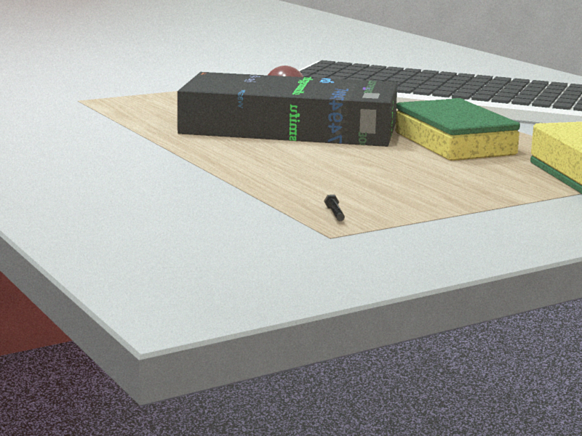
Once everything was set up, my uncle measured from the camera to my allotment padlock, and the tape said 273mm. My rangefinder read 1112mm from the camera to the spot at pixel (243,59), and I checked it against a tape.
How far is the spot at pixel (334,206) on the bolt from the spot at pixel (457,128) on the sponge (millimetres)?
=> 150mm.
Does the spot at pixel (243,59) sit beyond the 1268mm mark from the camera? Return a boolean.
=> False
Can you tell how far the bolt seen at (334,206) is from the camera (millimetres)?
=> 665mm.
